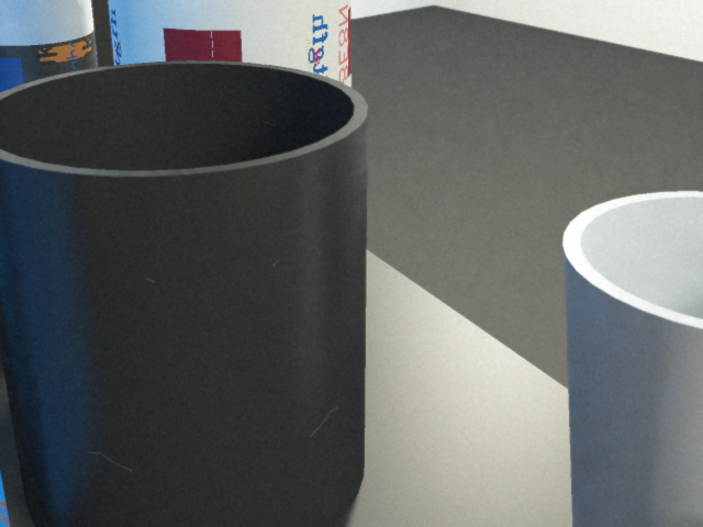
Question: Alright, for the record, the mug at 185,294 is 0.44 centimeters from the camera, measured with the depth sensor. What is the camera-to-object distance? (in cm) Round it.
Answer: Roughly 20 centimeters. The 0.44 centimeters figure must have the wrong number or unit.

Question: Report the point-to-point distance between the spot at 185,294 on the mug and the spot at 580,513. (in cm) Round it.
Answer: Just about 9 centimeters.

